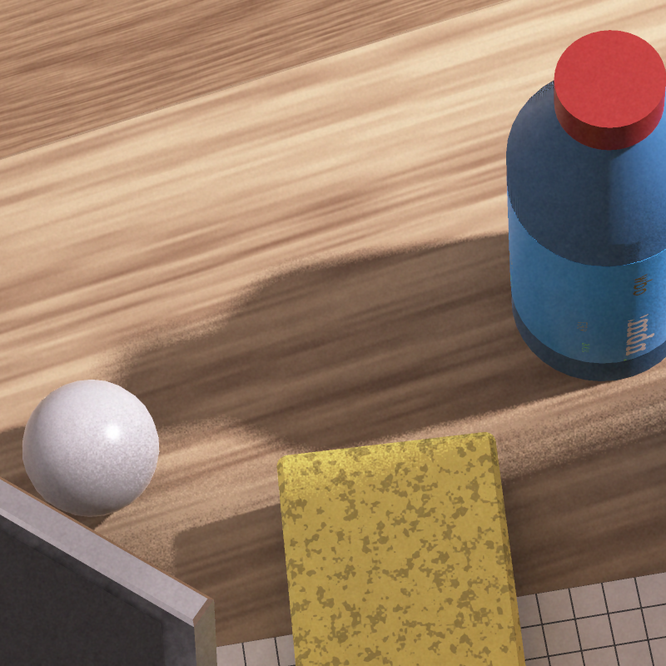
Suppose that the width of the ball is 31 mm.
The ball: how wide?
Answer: 31 mm
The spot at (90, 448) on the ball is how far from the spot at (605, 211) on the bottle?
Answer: I get 130 mm.
